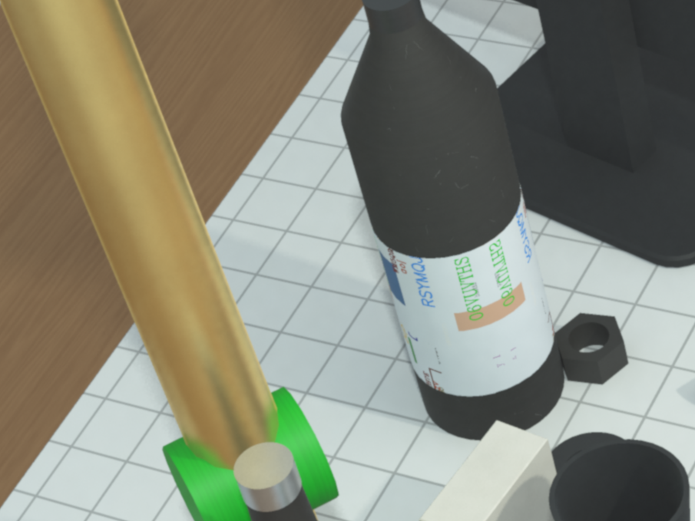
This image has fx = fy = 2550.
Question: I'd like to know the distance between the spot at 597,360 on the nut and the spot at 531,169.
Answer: 0.194 m

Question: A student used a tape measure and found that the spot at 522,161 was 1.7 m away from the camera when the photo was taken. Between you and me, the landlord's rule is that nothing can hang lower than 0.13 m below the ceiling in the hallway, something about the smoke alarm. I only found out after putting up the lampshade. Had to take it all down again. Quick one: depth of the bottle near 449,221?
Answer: 1.417 m

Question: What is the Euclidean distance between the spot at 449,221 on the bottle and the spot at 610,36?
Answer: 0.237 m

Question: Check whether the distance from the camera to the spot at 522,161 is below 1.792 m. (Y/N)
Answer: Y

